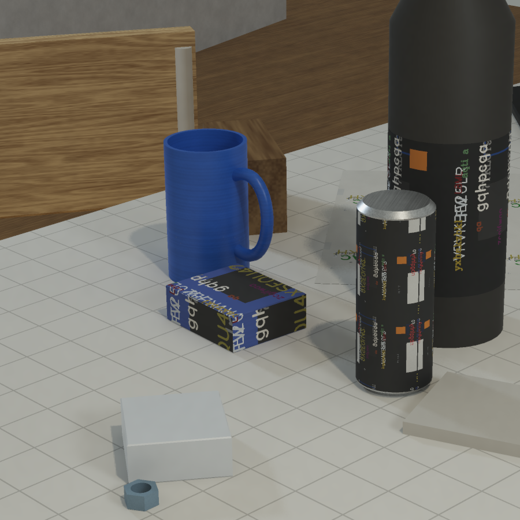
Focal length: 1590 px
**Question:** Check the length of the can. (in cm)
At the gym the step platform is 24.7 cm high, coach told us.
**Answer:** 14 cm

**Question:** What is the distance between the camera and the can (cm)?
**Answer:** 105.7 cm

